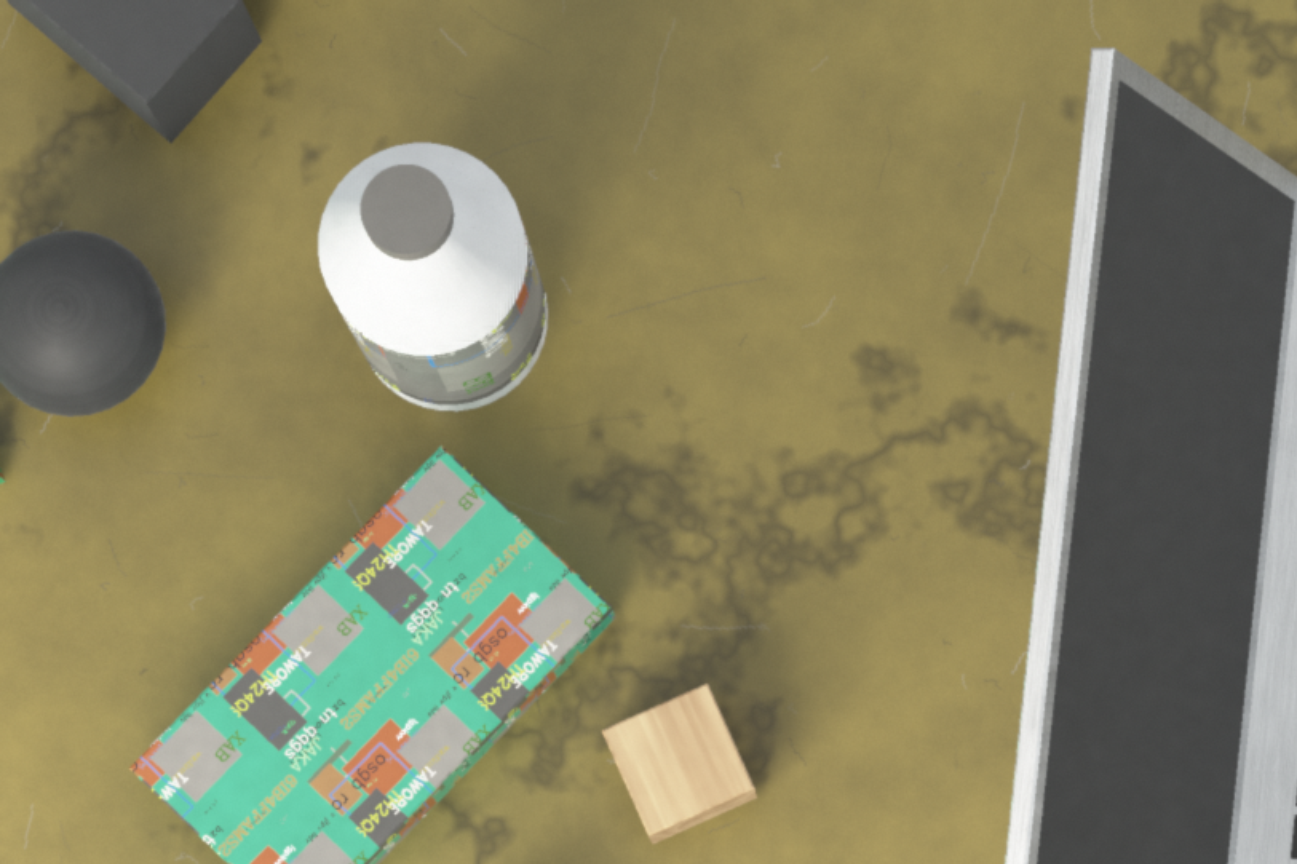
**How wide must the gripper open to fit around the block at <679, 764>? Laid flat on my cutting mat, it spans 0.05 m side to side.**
From what you told me, 0.05 m.

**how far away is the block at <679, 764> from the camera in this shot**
The depth is 2.58 m.

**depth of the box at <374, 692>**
That's 2.59 m.

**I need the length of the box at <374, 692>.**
0.2 m.

